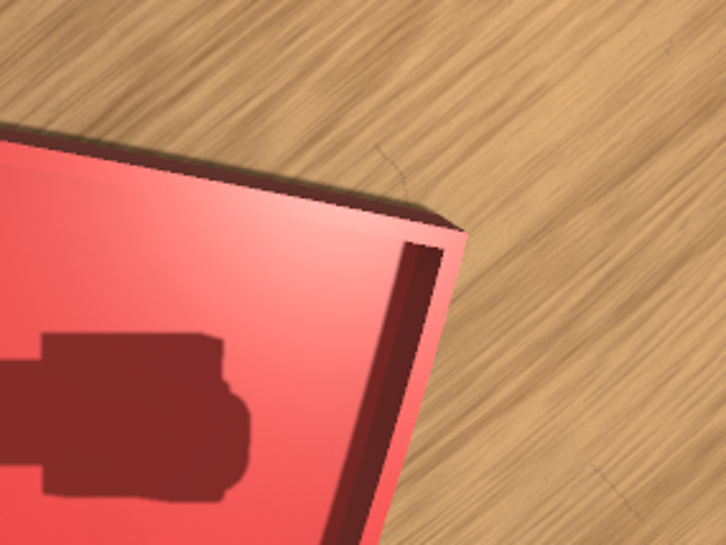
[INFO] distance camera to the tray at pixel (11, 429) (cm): 18.5
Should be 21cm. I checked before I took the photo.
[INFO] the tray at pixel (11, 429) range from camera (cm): 21
